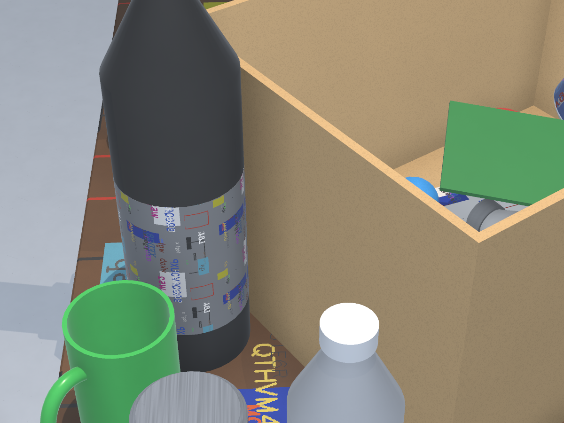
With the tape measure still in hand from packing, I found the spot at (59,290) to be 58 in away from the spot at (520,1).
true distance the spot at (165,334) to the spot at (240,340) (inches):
5.9
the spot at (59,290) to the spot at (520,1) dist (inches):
58
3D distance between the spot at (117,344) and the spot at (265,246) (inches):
5.4
